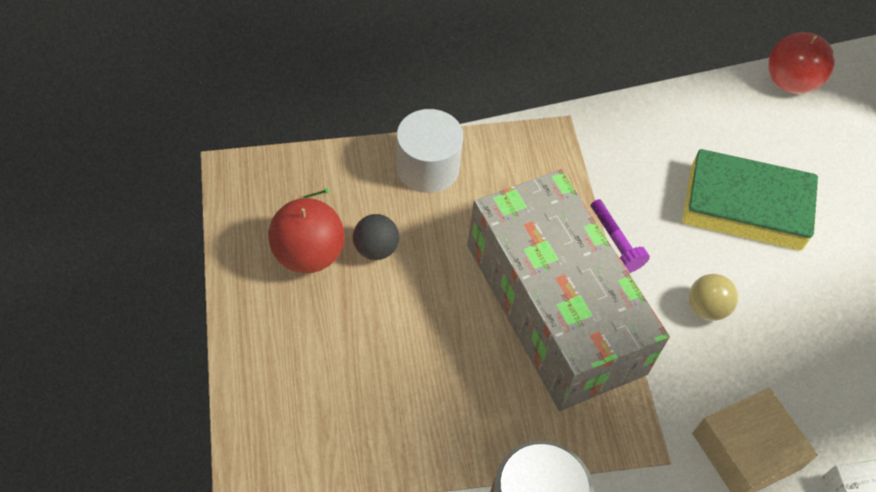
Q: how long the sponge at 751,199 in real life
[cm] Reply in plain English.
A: It's 11.3 centimeters long.
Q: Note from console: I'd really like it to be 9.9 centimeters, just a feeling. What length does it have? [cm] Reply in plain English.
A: It comes to about 11.3 centimeters.
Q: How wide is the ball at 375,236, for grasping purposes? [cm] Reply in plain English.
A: Close to 3.9 centimeters.
